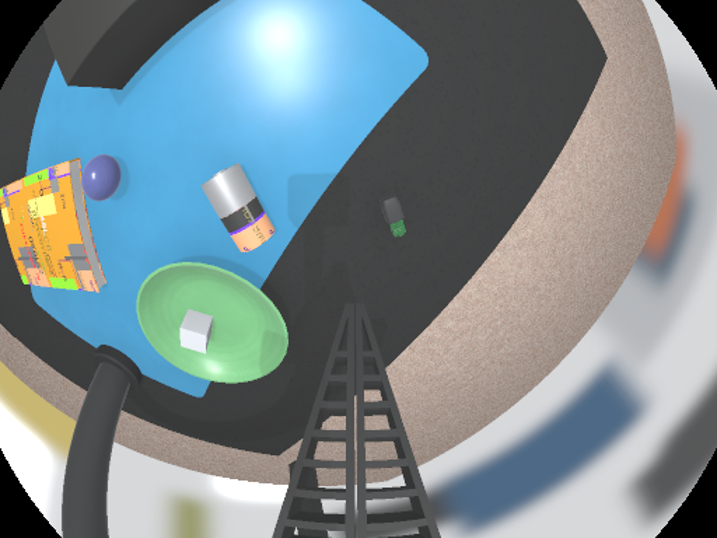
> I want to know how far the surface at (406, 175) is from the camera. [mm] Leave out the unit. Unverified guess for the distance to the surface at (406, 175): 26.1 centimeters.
204
